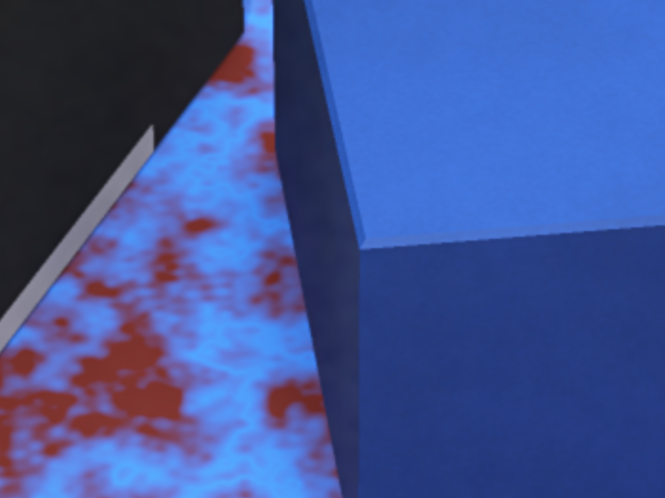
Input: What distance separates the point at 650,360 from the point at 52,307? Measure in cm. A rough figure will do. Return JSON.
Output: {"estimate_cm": 9}
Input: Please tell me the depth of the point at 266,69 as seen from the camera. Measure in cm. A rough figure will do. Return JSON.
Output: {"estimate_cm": 44}
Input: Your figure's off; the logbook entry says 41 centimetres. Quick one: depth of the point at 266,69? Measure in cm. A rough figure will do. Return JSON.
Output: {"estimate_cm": 41}
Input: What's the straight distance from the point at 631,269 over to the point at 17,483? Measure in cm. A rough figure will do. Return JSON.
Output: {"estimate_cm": 8}
